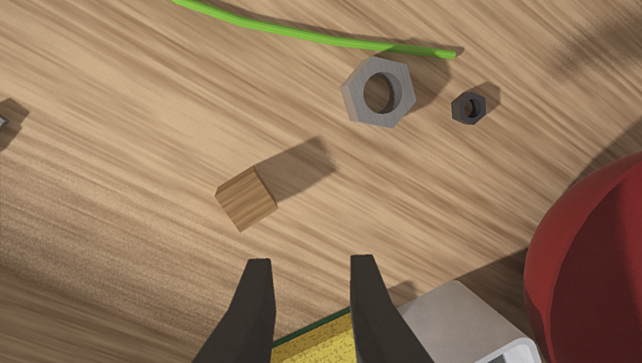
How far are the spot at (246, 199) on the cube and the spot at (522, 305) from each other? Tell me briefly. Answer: Approximately 9.5 inches.
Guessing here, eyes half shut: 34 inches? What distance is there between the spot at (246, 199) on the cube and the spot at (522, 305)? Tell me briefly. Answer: Looks like 9.5 inches.
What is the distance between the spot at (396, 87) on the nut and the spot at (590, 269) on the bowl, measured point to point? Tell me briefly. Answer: Looks like 8.9 inches.
